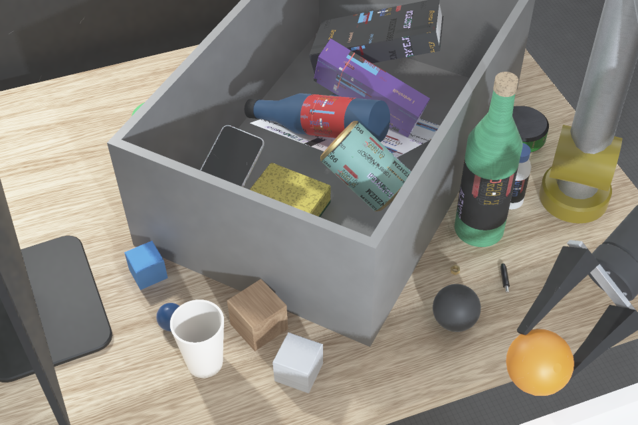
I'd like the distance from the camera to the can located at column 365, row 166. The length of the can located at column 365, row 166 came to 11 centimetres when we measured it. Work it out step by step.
Real size ≈ 11.0 cm (given)
Endpoints: (336, 138), (396, 194)
Apparent size = √((396 - 336)² + (194 - 138)²) = 82 px
Focal length ≈ 940 px
Distance from the camera = focal length · real size / apparent size = 940 · 11.0 / 82 = 126.1 cm
